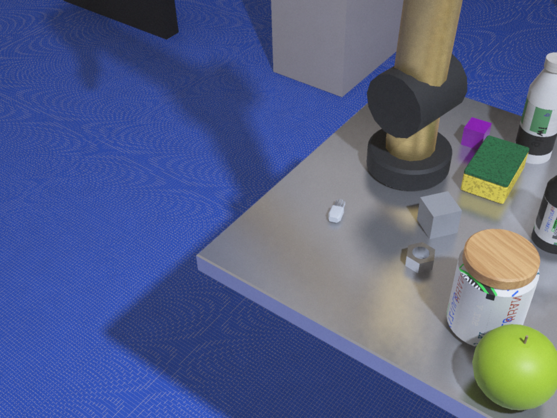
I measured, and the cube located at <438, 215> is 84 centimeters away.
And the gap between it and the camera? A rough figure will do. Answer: 84 centimeters
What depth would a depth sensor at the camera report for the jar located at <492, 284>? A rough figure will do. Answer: About 67 centimeters
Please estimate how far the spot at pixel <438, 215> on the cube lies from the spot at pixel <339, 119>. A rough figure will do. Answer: About 140 centimeters
